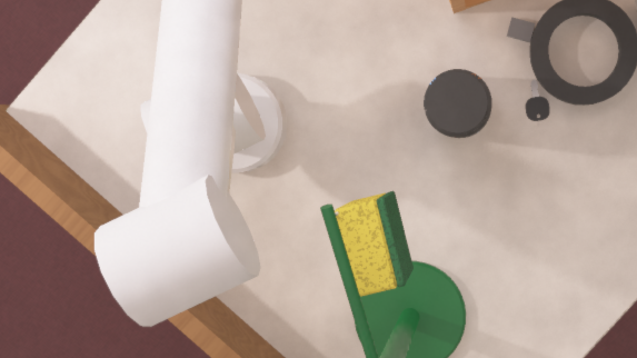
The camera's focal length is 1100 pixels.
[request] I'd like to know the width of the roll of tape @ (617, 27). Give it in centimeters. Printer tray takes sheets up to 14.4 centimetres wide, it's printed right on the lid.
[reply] I'd say 11.2 centimetres.
